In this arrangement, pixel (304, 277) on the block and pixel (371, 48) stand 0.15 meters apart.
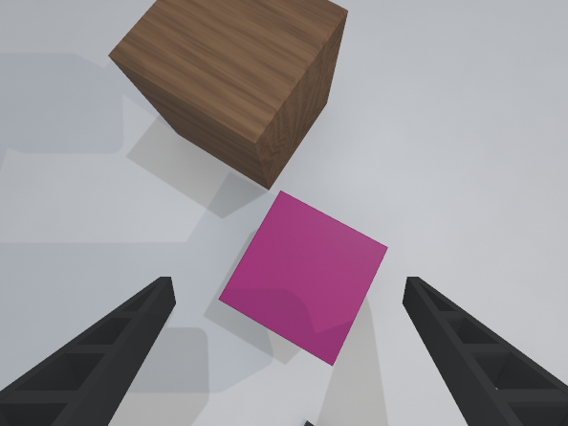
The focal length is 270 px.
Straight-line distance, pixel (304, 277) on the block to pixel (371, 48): 0.15 meters.
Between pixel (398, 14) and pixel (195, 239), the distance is 0.187 meters.
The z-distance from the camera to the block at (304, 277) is 0.097 meters.
